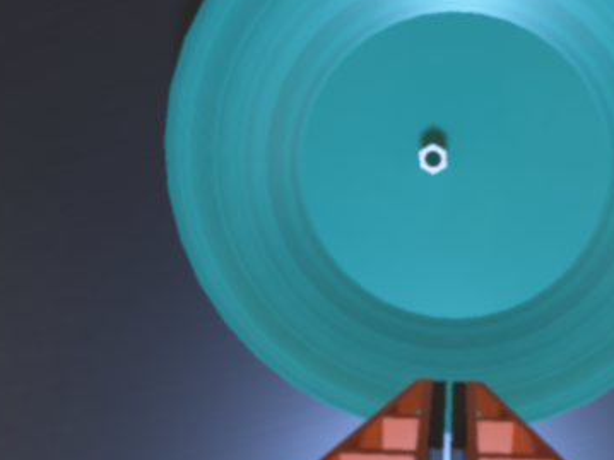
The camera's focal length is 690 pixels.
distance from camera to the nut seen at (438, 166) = 25.9 cm
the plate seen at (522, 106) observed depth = 25.2 cm
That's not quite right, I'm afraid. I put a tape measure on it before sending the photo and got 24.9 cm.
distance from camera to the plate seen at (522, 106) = 24.9 cm
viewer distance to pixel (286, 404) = 30.5 cm
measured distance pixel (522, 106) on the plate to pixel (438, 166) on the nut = 3.8 cm
